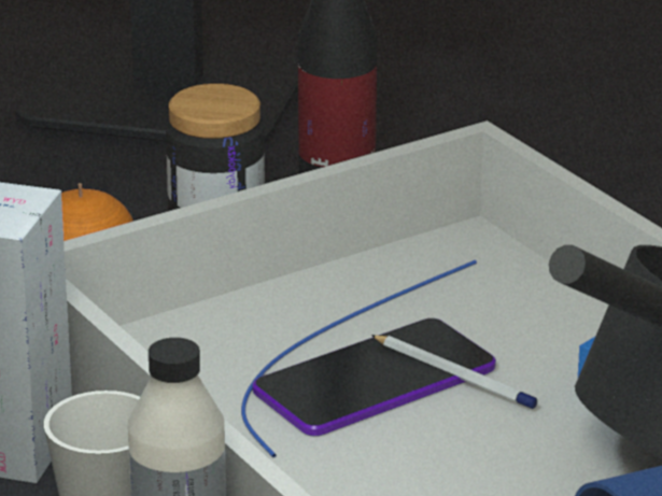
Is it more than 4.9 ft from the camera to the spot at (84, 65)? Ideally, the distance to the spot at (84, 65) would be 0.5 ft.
Yes
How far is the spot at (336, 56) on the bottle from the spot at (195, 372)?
1.6 ft or so.
